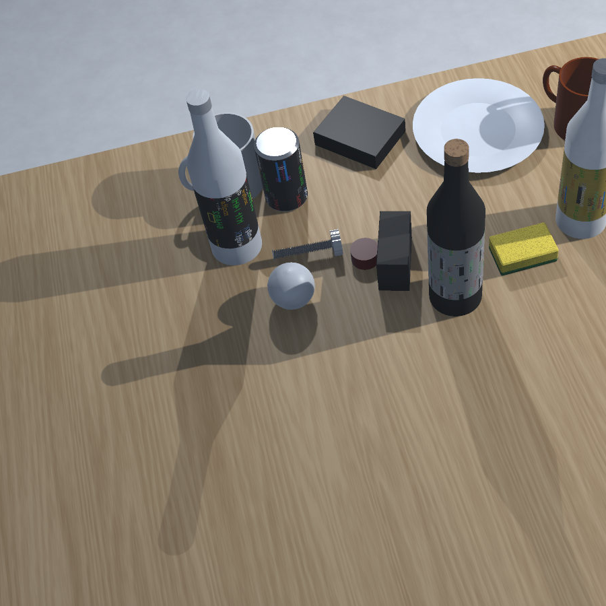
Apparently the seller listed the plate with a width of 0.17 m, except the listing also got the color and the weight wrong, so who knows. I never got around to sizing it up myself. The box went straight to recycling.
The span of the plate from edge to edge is 0.21 m.
